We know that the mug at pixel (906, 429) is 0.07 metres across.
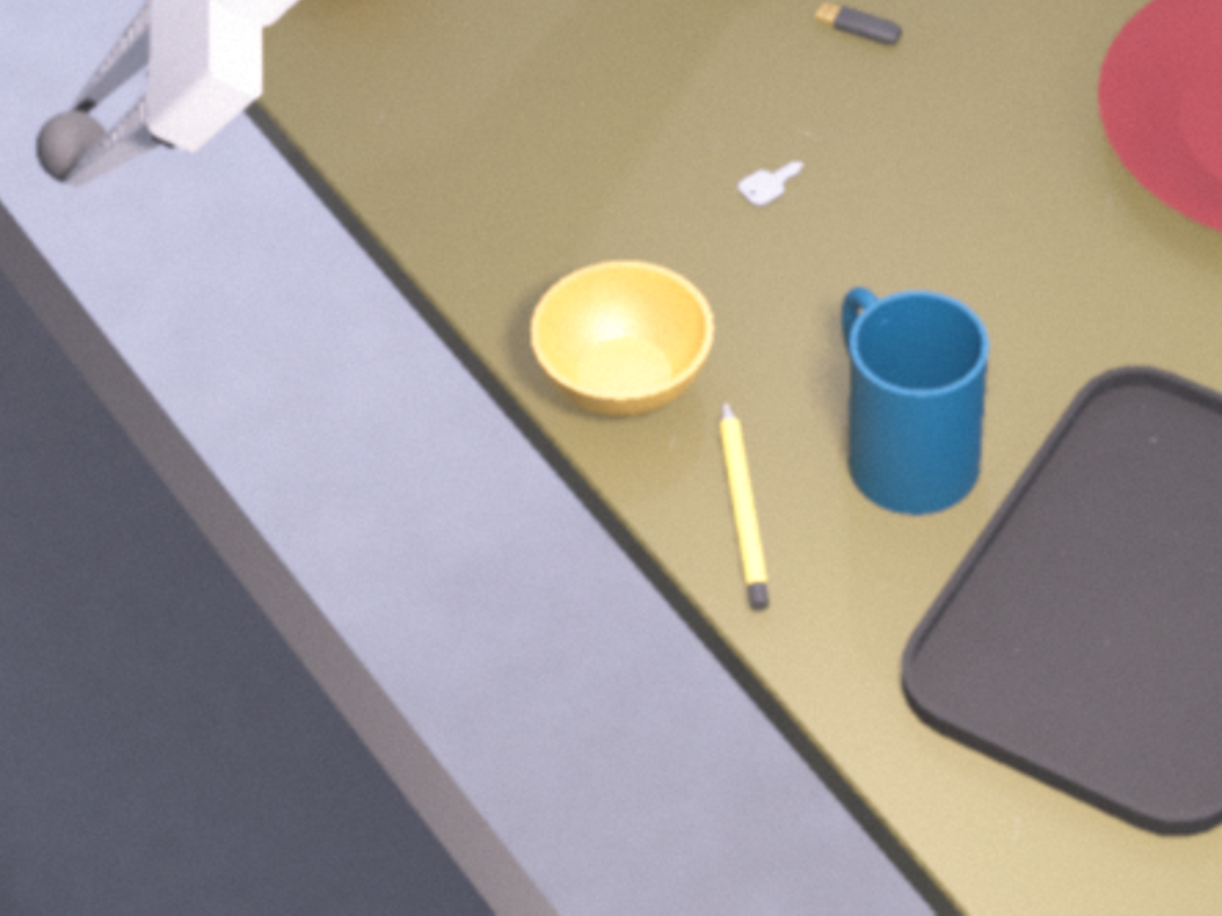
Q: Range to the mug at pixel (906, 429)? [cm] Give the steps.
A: Real span ~ 7.0 cm (given)
Edges: (850, 401), (983, 401)
Span in pixels = 983 - 850 = 133 px
Focal length ~ 3740 px
Depth = focal length * real span / span in pixels = 3740 * 7.0 / 133 = 196.8 cm
